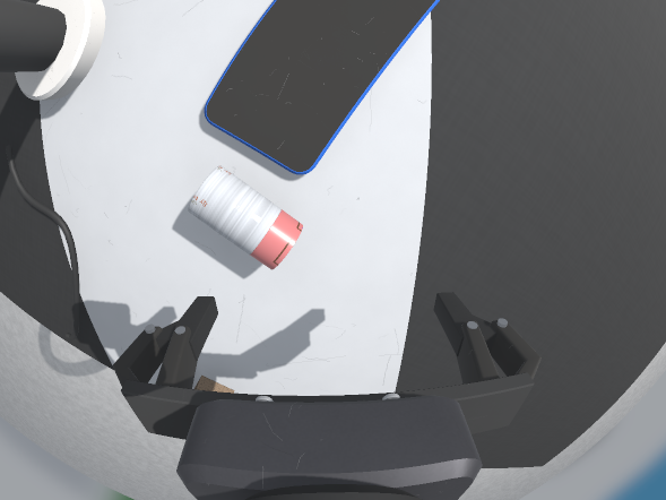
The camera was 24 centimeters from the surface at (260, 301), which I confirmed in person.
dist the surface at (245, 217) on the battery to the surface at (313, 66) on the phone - 10.2 centimeters.
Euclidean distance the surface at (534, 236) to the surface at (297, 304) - 21.2 centimeters.
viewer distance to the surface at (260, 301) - 24 centimeters.
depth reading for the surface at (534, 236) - 22.6 centimeters.
